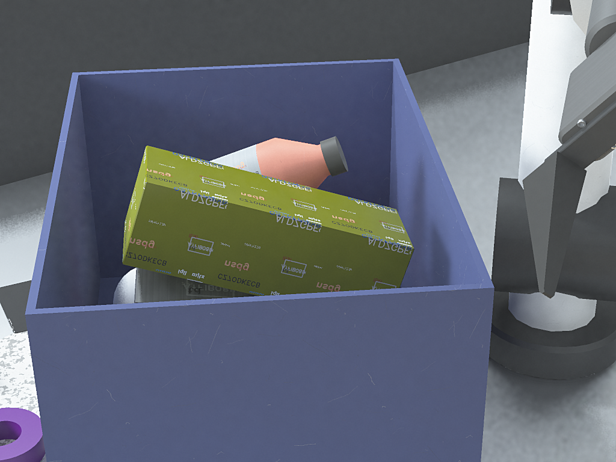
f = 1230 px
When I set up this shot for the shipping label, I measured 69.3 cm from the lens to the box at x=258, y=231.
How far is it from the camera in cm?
69.3
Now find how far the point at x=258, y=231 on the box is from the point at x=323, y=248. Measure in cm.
3.9
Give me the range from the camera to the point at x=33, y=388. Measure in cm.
84.2
